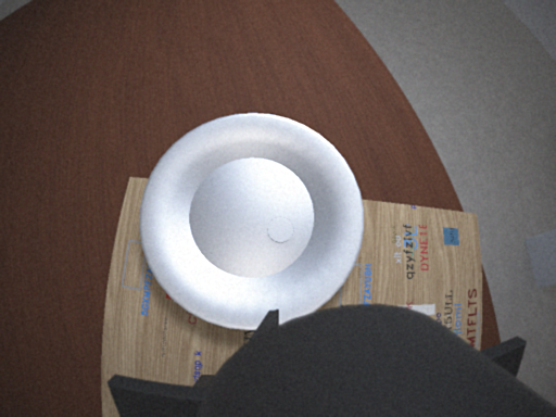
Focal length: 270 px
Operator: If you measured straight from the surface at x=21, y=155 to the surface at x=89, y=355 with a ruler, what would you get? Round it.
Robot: approx. 0.29 m
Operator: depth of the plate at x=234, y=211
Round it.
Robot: approx. 0.25 m
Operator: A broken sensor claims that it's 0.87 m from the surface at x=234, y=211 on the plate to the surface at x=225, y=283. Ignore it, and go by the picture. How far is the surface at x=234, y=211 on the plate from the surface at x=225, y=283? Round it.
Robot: approx. 0.07 m
